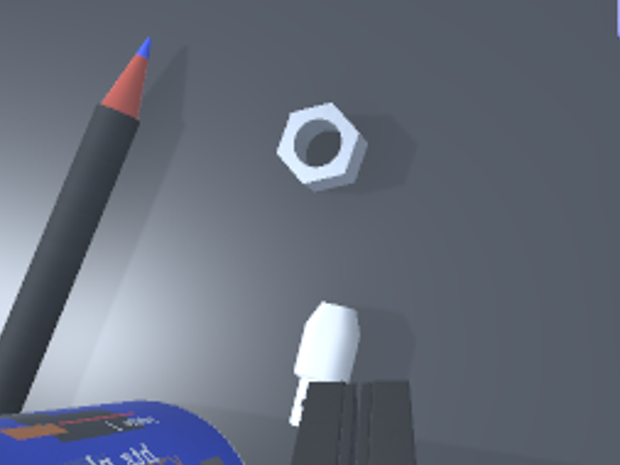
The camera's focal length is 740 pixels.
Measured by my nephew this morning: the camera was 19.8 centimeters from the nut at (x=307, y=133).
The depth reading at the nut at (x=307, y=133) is 19.8 centimeters.
